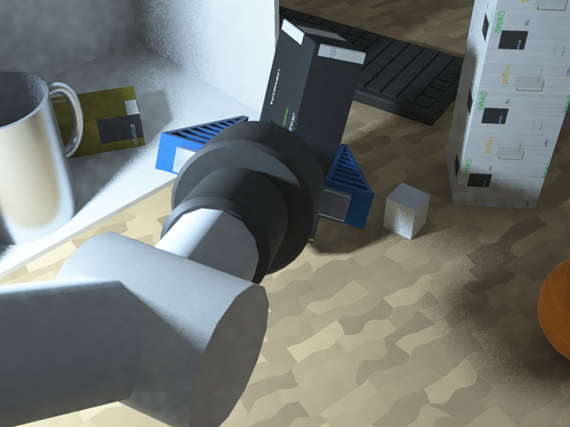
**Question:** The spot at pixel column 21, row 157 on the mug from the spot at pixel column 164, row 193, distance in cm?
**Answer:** 14 cm

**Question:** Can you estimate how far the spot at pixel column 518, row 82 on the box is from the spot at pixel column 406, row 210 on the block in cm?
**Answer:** 13.1 cm

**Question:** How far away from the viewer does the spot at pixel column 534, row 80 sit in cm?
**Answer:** 51.1 cm

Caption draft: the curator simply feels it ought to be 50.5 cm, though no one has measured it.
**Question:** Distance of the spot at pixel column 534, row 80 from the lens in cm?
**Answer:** 51.1 cm

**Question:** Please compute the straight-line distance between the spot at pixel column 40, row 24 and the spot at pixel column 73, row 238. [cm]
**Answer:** 27.9 cm

